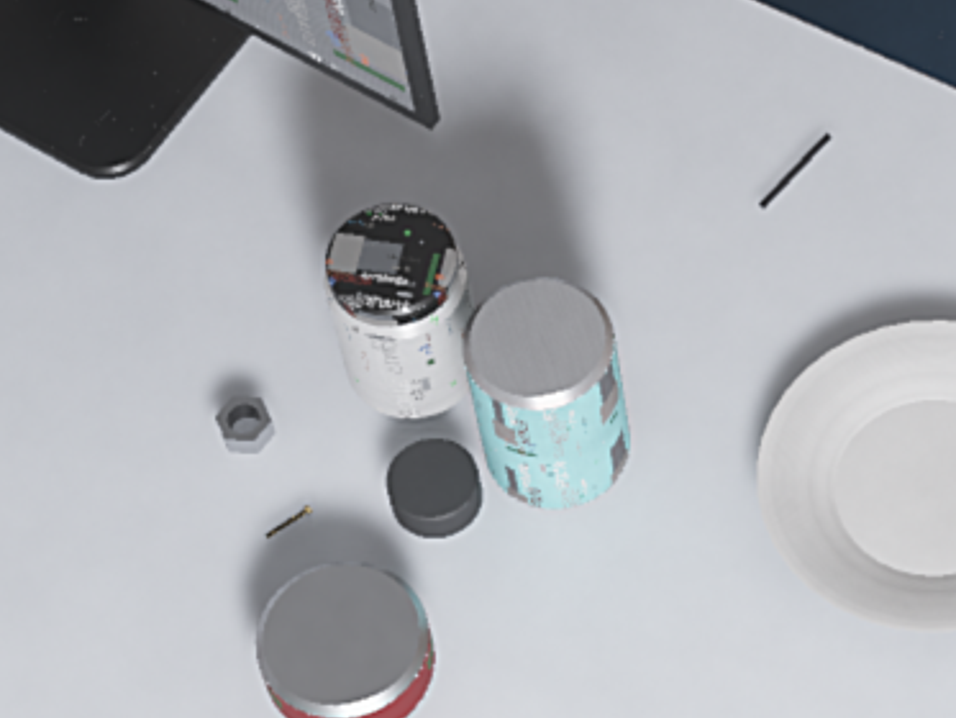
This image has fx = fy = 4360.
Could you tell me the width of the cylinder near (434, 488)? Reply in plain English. About 4 centimeters.
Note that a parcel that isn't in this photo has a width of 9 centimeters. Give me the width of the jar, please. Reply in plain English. It's about 7 centimeters across.
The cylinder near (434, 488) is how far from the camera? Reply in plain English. Roughly 217 centimeters from the viewpoint.
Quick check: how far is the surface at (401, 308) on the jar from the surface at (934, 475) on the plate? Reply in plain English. Roughly 28 centimeters.
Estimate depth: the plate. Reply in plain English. Looks like 219 centimeters.
